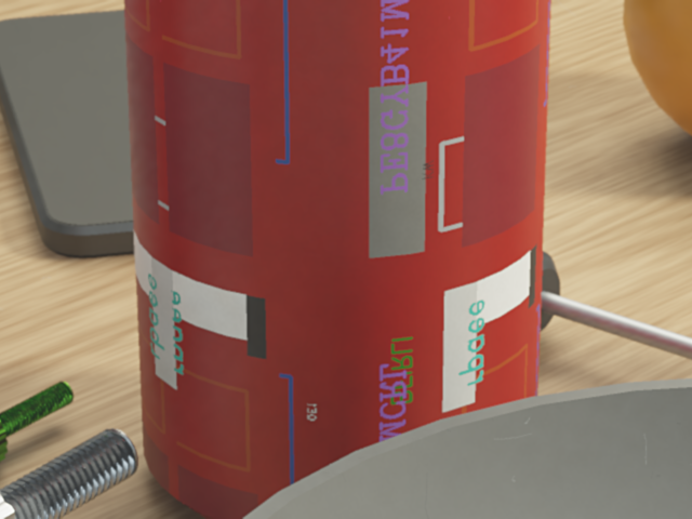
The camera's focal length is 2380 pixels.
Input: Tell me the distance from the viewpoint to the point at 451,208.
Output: about 39.6 centimetres
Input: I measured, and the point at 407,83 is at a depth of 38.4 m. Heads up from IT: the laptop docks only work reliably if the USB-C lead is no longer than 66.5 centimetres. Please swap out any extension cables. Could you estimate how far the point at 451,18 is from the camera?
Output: about 38.3 centimetres
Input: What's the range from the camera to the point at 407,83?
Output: 38.4 m can't be right. It looks like about 38.4 centimetres.
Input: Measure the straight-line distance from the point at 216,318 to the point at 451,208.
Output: about 4.5 centimetres
